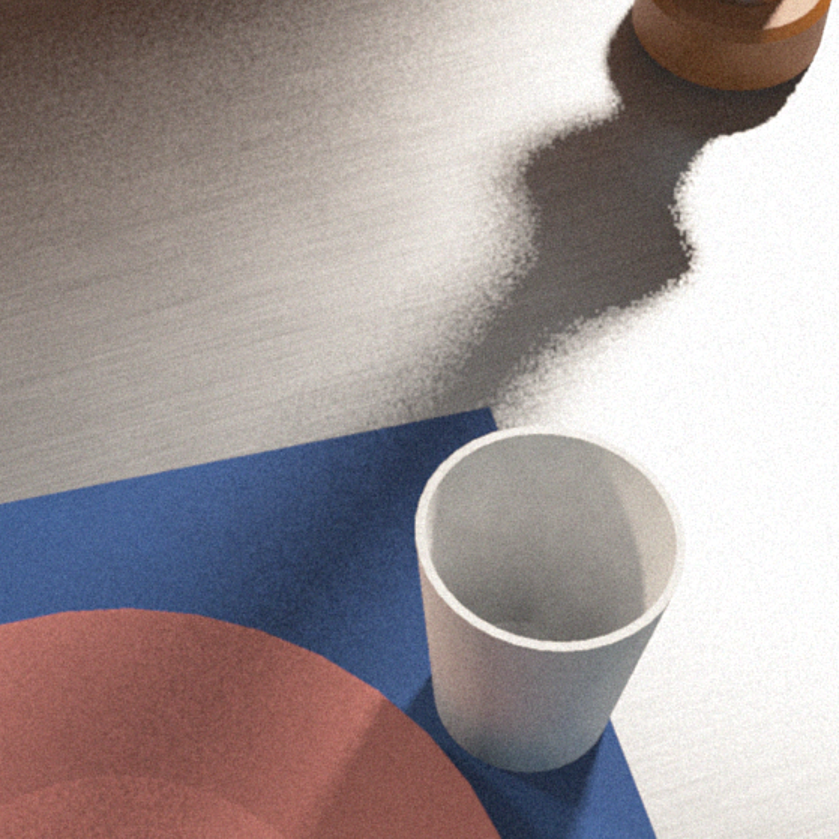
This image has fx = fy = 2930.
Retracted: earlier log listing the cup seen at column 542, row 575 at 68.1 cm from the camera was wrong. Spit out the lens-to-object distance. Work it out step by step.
Actual span: about 8.0 cm
Edges: (426, 611), (679, 581)
Span in the image = sqrt((679 - 426)^2 + (611 - 581)^2) = 255 px
Distance from the camera = focal length * actual span / span in the image = 2930 * 8.0 / 255 = 91.9 cm
